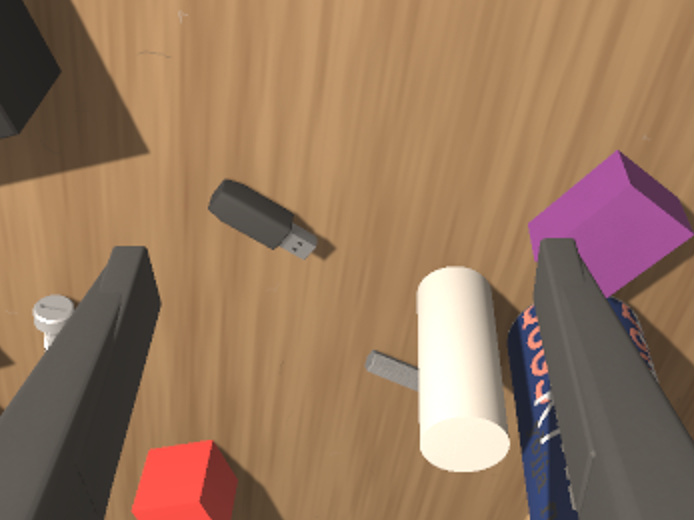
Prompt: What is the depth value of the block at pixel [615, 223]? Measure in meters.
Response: Approximately 0.278 m.

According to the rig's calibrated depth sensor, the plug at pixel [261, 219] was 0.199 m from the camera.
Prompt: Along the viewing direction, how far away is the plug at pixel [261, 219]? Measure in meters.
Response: 0.199 m.

